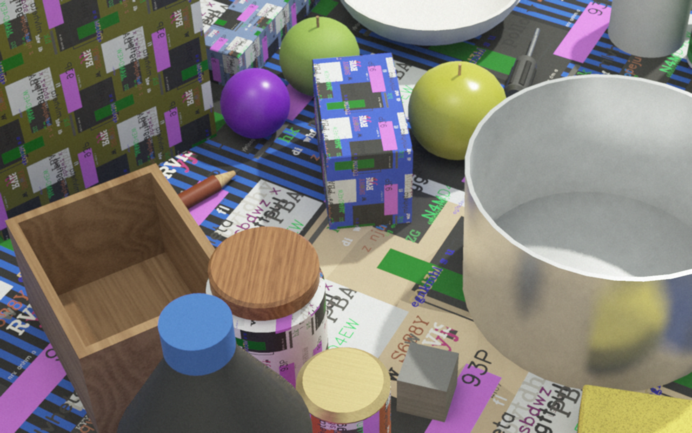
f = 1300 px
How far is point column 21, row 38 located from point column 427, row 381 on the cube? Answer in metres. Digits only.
0.362

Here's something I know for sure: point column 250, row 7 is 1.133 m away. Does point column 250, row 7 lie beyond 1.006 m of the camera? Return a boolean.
true

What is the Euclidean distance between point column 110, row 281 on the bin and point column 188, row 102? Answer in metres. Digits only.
0.164

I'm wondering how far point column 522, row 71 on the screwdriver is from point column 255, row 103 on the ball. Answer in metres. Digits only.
0.231

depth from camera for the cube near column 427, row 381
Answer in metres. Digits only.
0.844

